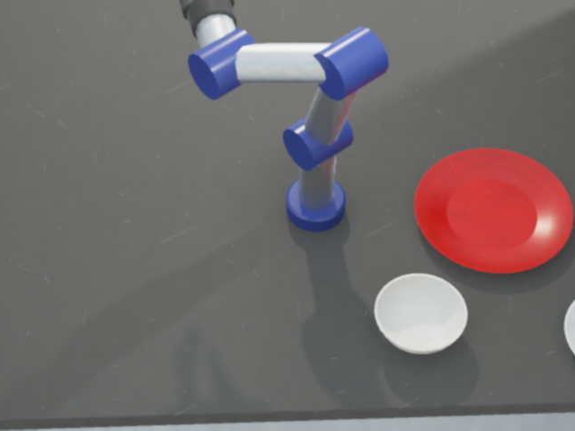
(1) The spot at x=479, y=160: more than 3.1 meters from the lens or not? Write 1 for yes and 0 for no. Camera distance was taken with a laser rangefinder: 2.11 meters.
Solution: 0
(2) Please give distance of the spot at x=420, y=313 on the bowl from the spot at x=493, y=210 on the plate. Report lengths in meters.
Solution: 0.24 meters
